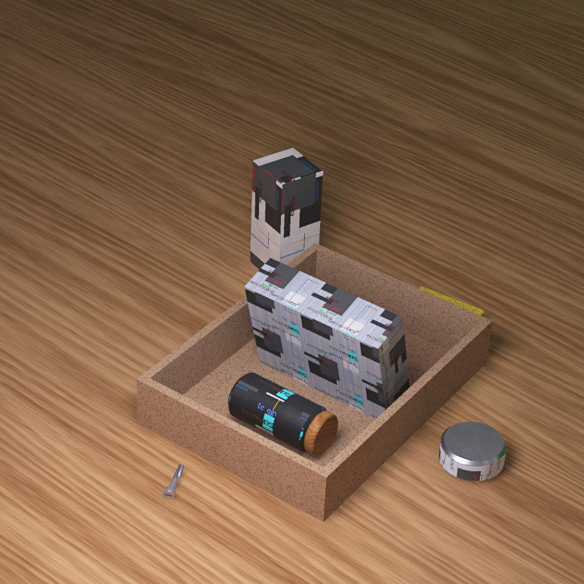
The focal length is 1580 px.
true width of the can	0.08 m.
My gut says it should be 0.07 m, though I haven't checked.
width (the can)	0.08 m.
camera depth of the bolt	1.97 m.
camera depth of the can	2.02 m.
